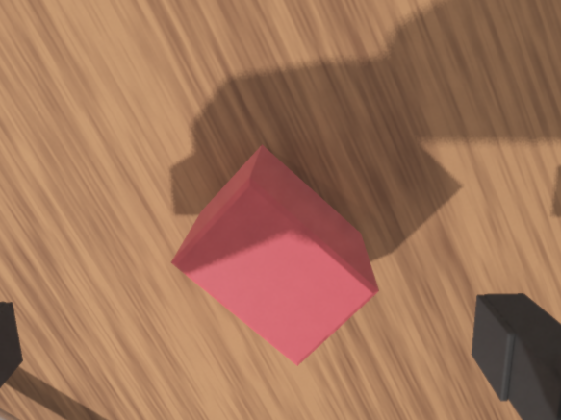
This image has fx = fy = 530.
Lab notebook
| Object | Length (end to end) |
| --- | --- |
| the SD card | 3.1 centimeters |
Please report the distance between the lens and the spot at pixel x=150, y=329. Roughly 18.9 centimeters from the viewpoint.
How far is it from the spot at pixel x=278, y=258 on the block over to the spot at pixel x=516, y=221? Estimated: 8.7 centimeters.
